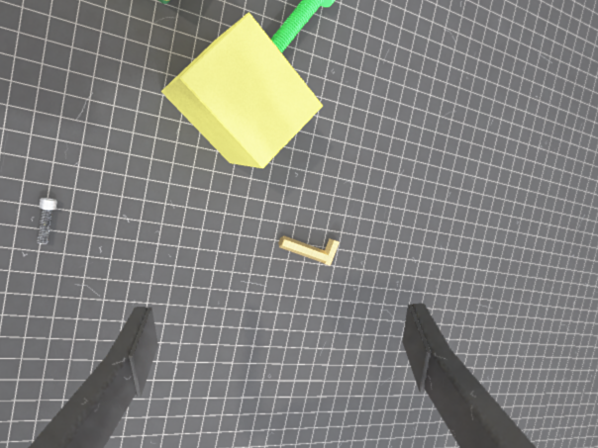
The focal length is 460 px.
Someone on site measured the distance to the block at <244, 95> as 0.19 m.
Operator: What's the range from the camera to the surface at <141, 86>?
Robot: 0.223 m
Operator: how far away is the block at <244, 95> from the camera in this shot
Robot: 0.19 m
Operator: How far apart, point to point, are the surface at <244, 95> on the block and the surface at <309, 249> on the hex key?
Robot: 0.108 m
